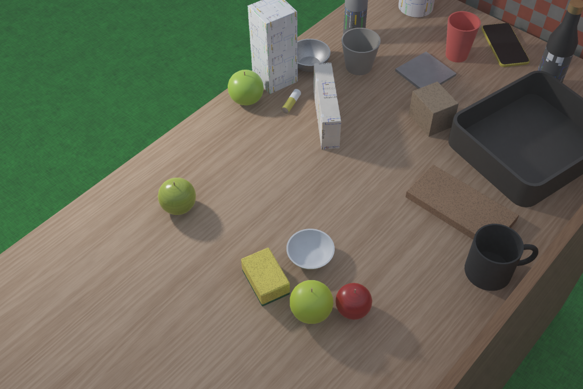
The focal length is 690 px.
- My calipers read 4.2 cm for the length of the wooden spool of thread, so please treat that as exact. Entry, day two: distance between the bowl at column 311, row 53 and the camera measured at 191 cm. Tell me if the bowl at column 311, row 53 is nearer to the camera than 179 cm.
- nope
